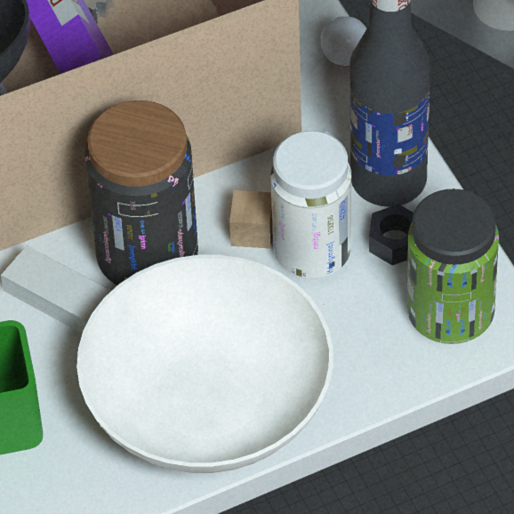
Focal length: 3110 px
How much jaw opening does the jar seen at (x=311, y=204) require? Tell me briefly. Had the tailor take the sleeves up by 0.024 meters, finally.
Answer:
About 0.06 meters.
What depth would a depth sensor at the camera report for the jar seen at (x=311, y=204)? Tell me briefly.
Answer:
2.3 meters from the camera.
